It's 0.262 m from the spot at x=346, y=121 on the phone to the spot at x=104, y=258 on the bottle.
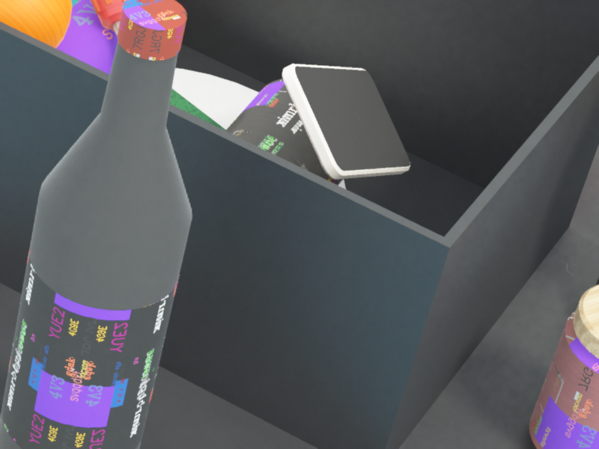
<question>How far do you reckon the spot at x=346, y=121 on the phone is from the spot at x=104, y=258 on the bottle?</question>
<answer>0.262 m.</answer>
